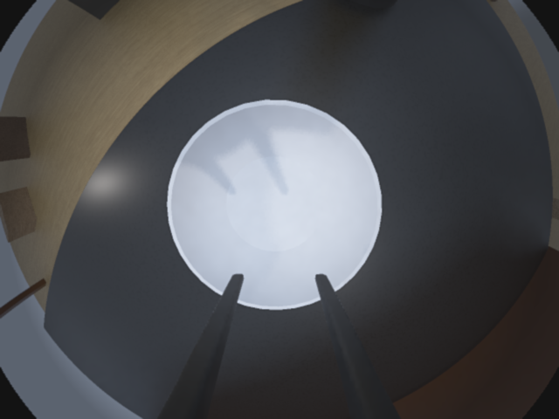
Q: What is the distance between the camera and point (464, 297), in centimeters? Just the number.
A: 18.2
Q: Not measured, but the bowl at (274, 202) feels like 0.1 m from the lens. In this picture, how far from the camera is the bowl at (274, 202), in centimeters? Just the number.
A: 15.2
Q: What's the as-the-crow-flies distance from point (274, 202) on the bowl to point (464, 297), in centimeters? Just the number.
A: 30.7
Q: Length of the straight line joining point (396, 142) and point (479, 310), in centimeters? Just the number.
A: 35.3
